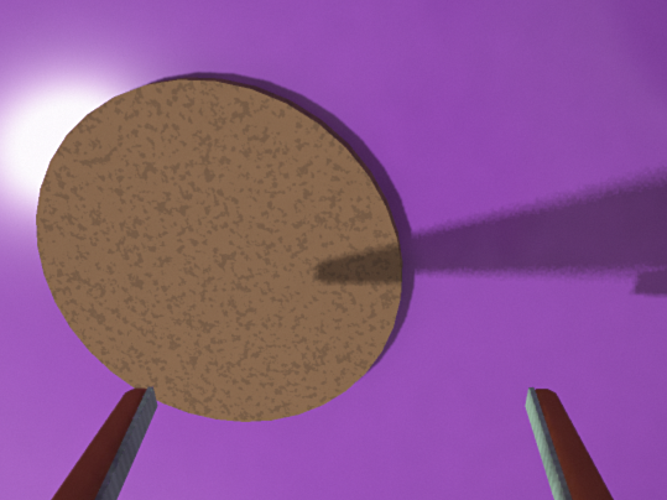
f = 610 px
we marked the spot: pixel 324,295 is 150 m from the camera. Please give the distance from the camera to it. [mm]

It looks closer to 146 millimetres, so I'd double-check that 150 m.

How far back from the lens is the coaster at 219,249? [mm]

146 millimetres

